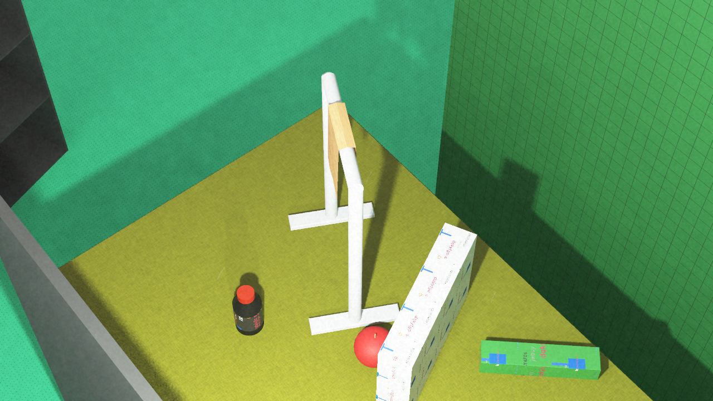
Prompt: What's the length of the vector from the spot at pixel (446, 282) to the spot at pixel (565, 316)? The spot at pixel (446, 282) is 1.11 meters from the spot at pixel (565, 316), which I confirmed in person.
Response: 1.11 meters

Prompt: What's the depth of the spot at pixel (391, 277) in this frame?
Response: 2.37 meters

